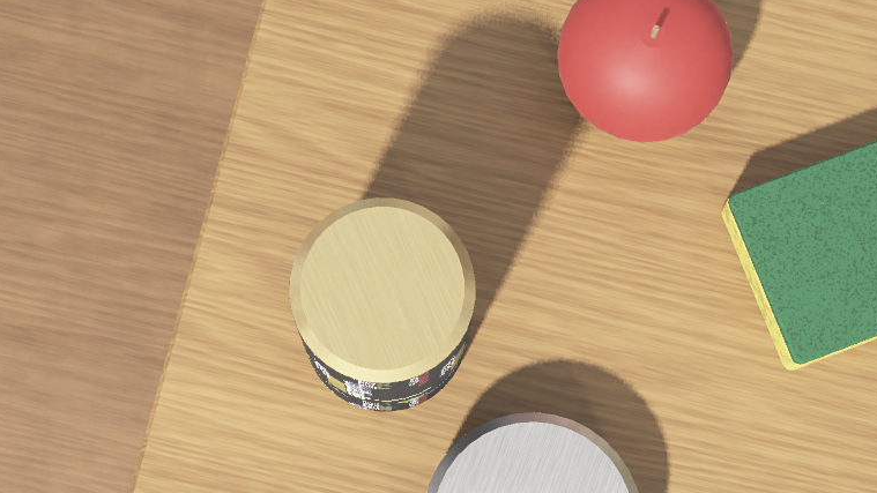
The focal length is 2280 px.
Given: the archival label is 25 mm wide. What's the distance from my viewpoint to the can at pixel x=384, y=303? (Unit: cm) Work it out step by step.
Physical size ≈ 6.4 cm
Endpoints: (299, 332), (472, 274)
Size in the image = √((472 − 299)² + (332 − 274)²) = 182 px
Depth = focal length × physical size / size in the image = 2280 × 6.4 / 182 = 80.2 cm
